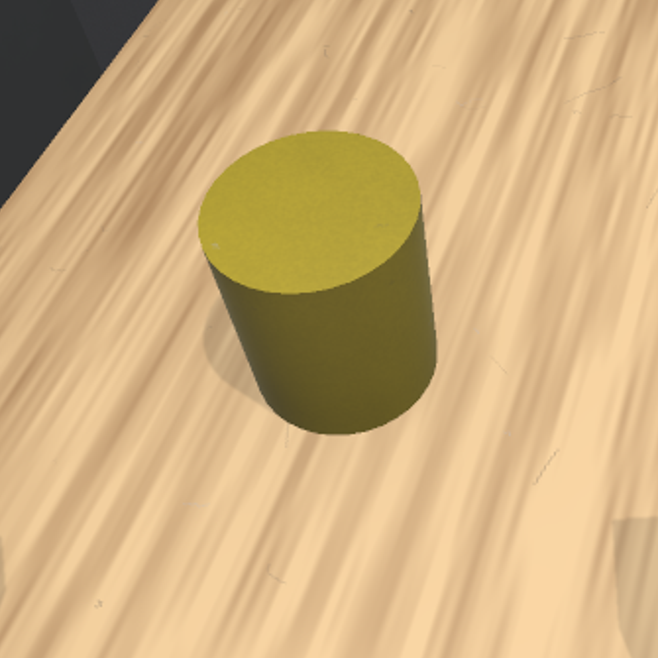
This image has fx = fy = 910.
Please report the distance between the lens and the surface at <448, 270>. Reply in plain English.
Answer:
The range from the camera to the surface at <448, 270> is 7.2 inches.
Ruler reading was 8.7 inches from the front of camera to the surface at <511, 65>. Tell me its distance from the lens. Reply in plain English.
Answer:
The surface at <511, 65> has a depth from the camera of 8.7 inches.
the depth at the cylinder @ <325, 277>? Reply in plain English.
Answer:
In camera coordinates, the cylinder @ <325, 277> has a depth of 5.3 inches.
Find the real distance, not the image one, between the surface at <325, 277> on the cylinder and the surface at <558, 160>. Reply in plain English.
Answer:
The 3D distance between the surface at <325, 277> on the cylinder and the surface at <558, 160> comes to 3.4 inches.
